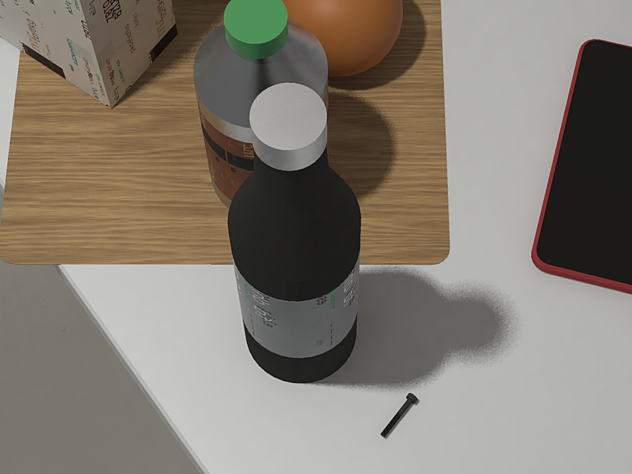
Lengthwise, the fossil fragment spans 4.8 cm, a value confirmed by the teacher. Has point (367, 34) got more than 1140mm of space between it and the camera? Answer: no
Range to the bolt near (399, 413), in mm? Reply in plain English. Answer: I'd estimate 717mm.
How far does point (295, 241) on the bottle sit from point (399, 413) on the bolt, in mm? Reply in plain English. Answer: 167mm or so.
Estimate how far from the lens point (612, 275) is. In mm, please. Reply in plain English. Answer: Close to 744mm.
